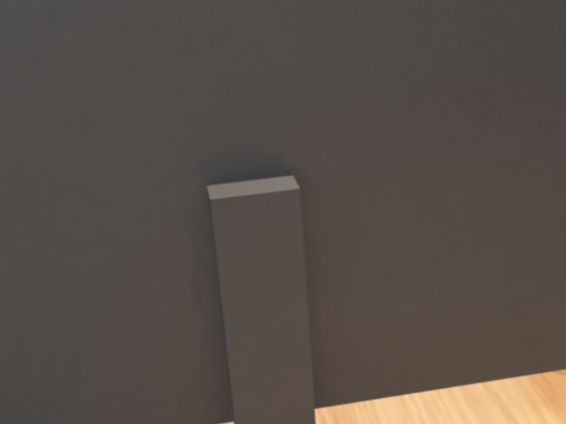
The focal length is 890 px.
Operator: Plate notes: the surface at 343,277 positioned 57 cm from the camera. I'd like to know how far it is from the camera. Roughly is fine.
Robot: 57 cm, as you mentioned.
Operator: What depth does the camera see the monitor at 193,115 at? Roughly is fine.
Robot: 52 cm from the camera.
